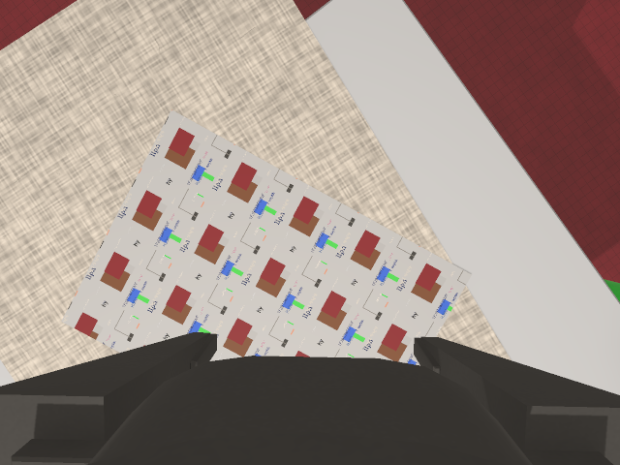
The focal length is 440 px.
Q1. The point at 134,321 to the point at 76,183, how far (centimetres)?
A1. Approximately 13 cm

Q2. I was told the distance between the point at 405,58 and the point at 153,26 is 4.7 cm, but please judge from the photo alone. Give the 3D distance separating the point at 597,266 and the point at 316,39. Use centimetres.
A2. Approximately 123.8 cm

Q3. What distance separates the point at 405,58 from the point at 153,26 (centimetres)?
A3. Approximately 21.6 cm

